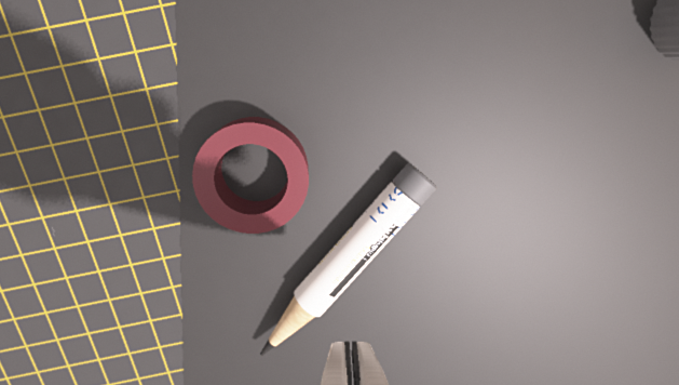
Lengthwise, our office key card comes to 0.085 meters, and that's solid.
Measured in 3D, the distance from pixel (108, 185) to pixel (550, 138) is 0.214 meters.
